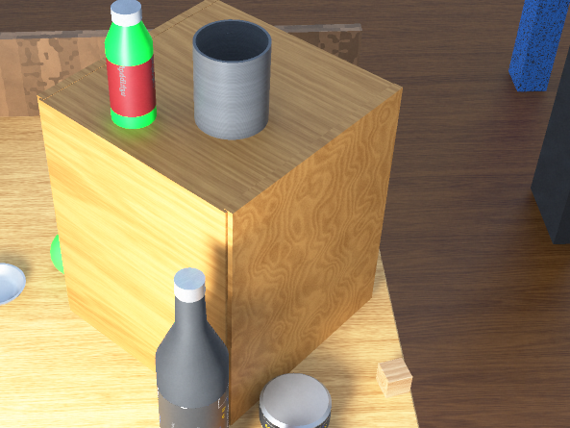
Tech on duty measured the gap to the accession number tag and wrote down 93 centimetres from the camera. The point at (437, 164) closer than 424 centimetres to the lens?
Yes
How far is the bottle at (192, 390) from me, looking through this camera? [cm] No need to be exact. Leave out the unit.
102
